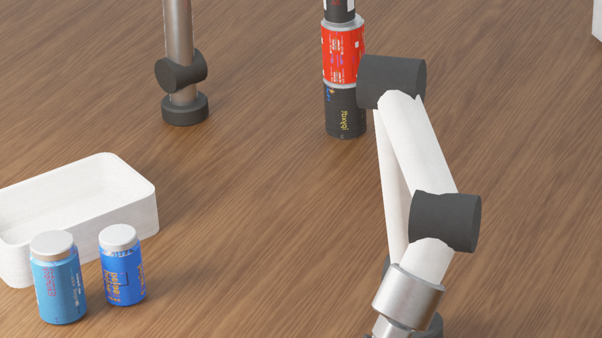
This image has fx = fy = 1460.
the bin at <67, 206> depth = 2.4 meters.
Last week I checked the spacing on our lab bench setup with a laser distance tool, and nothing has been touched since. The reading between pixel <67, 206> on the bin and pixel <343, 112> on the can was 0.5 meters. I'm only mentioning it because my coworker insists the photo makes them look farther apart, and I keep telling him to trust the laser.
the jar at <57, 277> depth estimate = 2.1 meters.
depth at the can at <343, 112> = 2.5 meters.
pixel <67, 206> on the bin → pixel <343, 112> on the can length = 0.5 meters.
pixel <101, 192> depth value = 2.4 meters.
